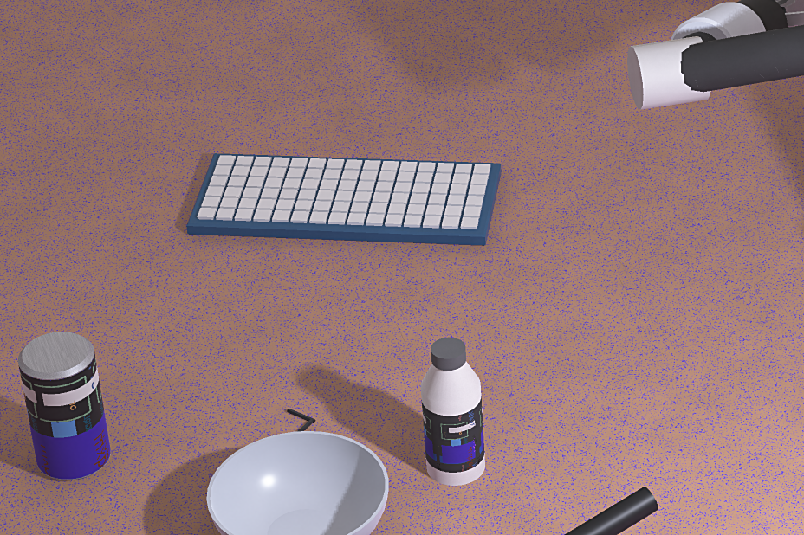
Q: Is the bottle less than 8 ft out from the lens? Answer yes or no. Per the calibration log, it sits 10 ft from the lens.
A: no
